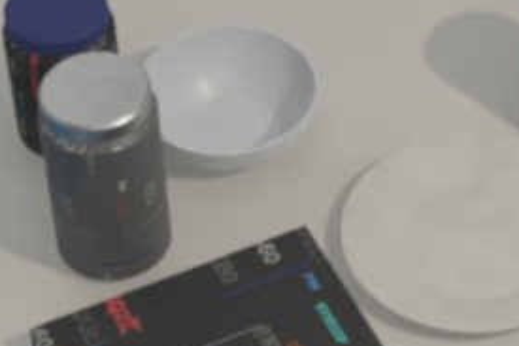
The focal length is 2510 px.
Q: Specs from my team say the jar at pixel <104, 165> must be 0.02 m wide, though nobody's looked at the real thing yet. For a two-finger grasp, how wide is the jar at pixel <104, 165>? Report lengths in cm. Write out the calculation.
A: Depth ≈ 158.9 cm
Edges: (46, 173), (164, 158)
Apparent size = √((164 - 46)² + (173 - 158)²) = 119 px
True size = depth · apparent size / focal length = 158.9 · 119 / 2510 = 7.5 cm
